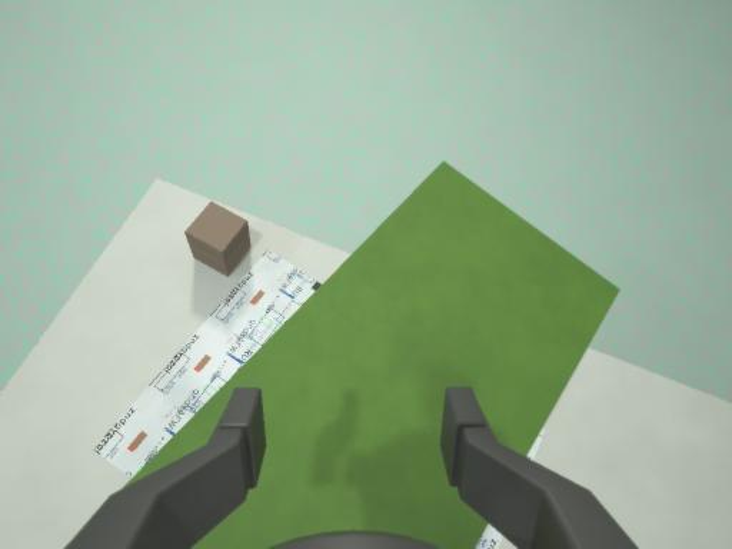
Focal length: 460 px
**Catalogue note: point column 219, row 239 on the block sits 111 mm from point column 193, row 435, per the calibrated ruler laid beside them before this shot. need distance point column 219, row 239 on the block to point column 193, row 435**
The Euclidean distance from point column 219, row 239 on the block to point column 193, row 435 measures 111 mm.

